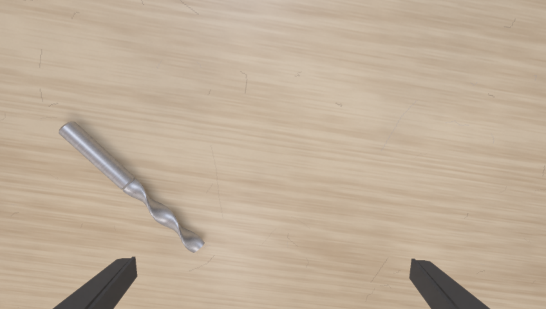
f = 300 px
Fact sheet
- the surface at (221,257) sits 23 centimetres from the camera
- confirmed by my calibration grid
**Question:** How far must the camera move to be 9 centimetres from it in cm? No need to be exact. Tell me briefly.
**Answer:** It works out to 14 centimetres.

